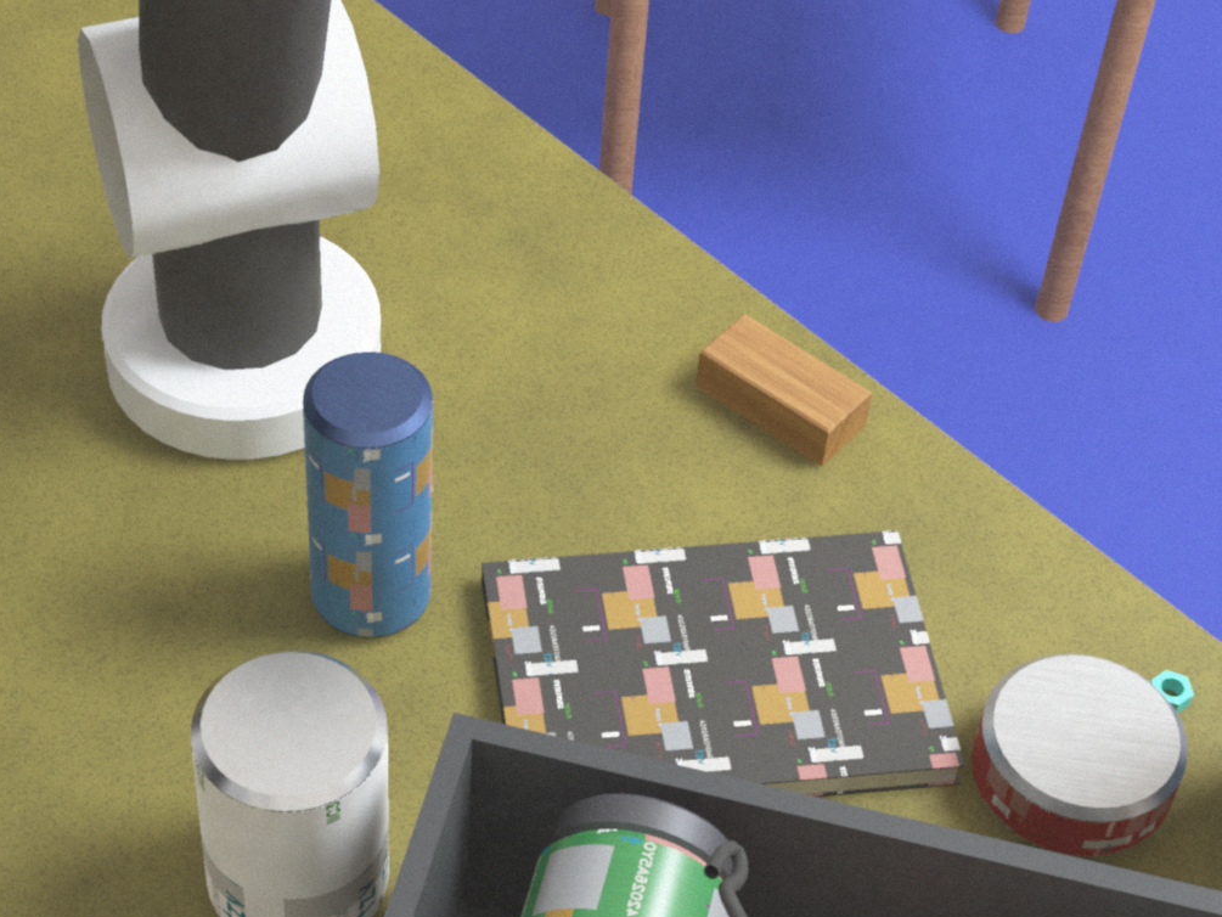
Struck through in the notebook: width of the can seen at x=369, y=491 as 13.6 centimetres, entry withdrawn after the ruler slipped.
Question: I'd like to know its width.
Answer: 5.2 centimetres

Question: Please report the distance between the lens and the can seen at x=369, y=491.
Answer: 104.9 centimetres

